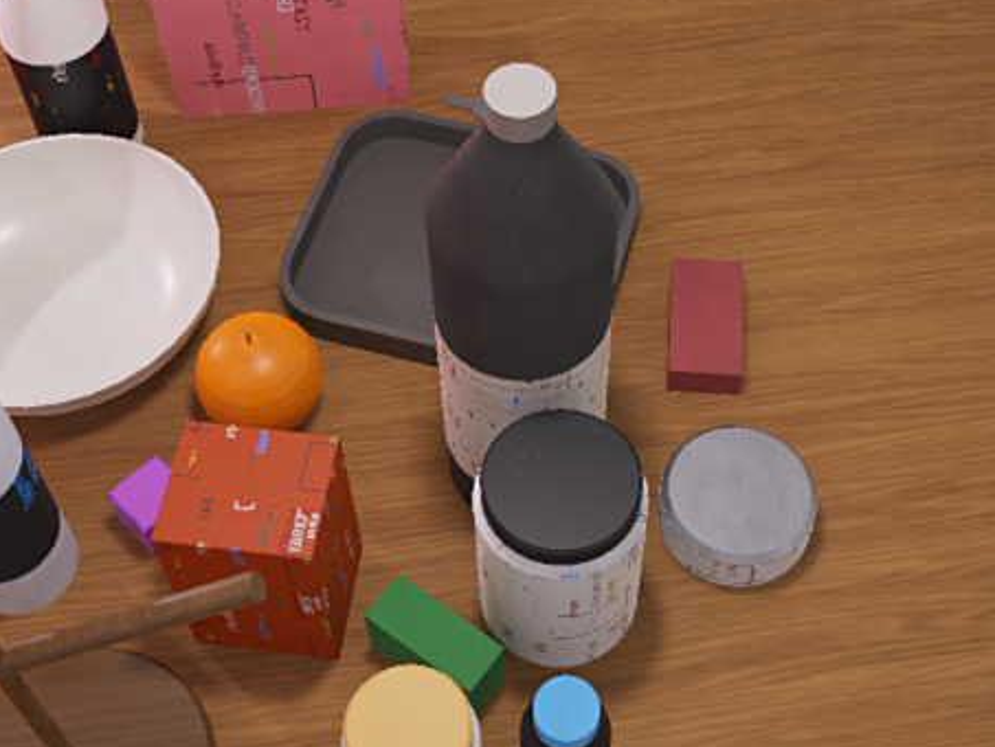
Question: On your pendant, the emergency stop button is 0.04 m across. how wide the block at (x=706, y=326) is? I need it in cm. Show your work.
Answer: Distance from the camera ≈ 90.7 cm
Endpoints: (668, 325), (740, 327)
Size in pixels = √((740 − 668)² + (327 − 325)²) = 72 px
Focal length ≈ 1530 px
Real size = distance from the camera × size in pixels / focal length = 90.7 × 72 / 1530 = 4.3 cm
